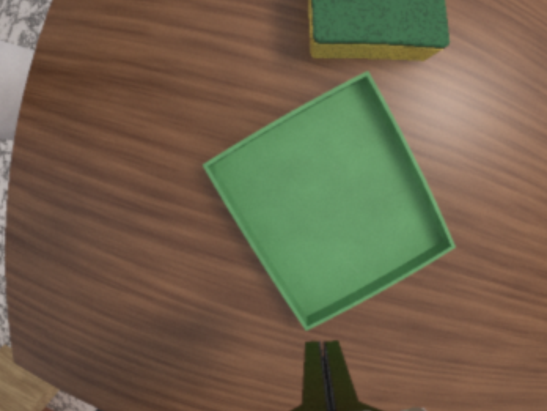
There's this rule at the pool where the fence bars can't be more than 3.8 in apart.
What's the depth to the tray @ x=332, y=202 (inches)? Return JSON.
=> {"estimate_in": 7.9}
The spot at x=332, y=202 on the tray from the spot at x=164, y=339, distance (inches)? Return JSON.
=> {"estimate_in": 6}
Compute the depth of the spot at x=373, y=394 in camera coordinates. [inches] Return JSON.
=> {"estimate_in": 8.9}
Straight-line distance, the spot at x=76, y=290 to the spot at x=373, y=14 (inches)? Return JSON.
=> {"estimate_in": 10.5}
